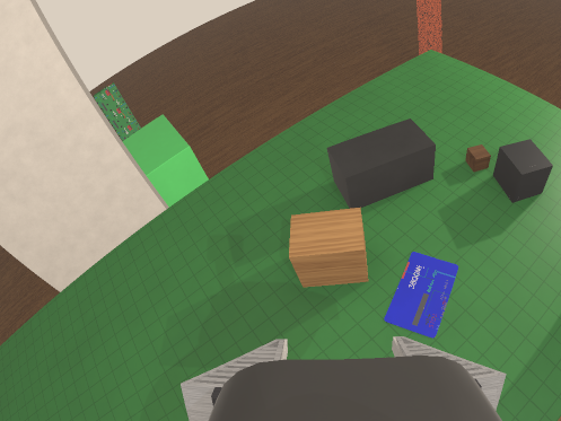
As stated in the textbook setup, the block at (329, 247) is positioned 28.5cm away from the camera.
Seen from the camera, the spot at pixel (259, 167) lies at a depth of 45.7cm.
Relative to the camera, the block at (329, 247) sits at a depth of 28.5cm.
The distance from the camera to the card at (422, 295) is 29cm.
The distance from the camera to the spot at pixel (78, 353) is 34.8cm.
